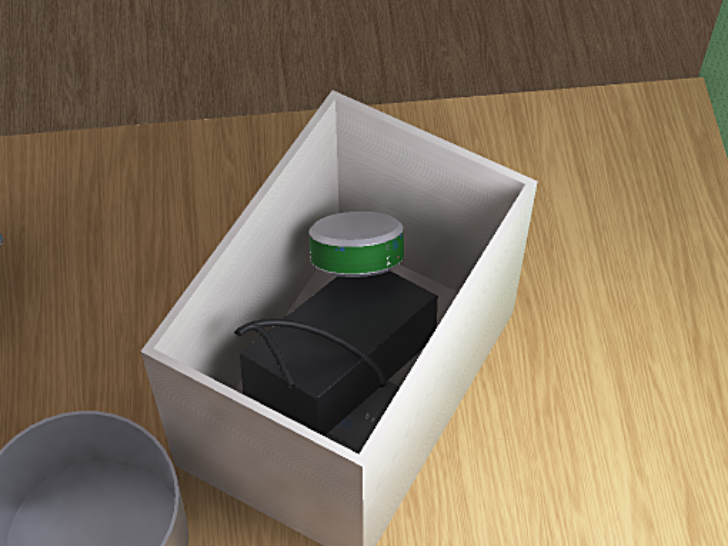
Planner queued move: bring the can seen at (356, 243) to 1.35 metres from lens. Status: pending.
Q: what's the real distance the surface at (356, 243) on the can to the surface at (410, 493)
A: 0.24 metres
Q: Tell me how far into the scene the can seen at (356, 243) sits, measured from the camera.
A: 1.19 metres
